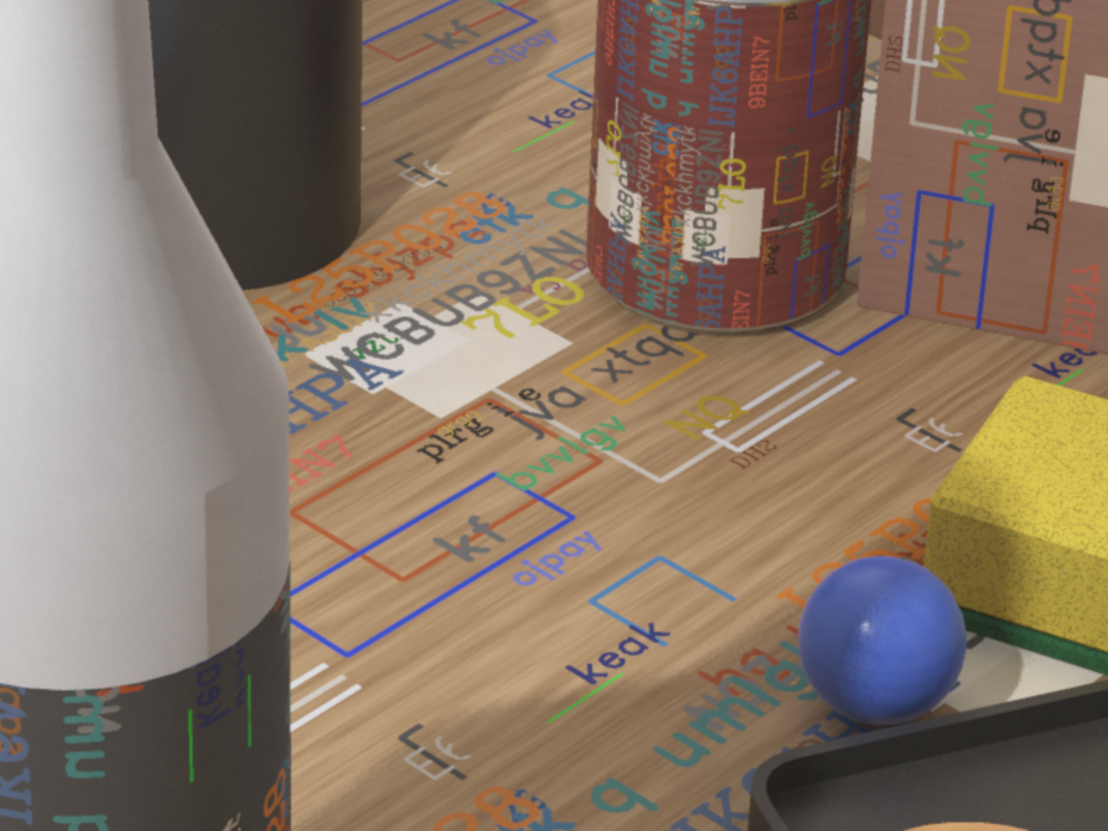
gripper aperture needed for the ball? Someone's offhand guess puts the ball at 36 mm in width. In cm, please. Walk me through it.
Distance ≈ 85.7 cm
Opposite edges: (822, 581), (941, 700)
Apparent size = √((941 − 822)² + (700 − 581)²) = 168 px
Focal length ≈ 3660 px
True size = distance × apparent size ÷ focal length = 85.7 × 168 ÷ 3660 = 3.9 cm
